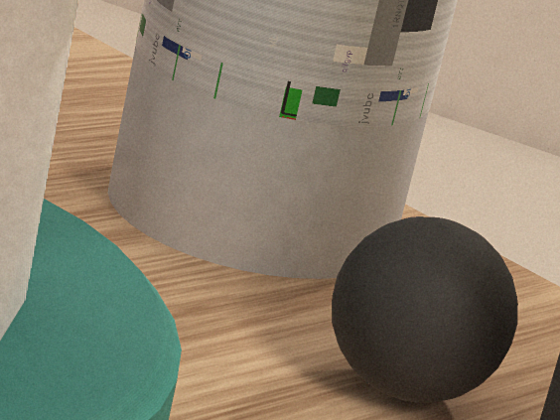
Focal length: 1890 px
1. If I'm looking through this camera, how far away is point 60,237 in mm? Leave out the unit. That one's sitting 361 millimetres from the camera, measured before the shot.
361
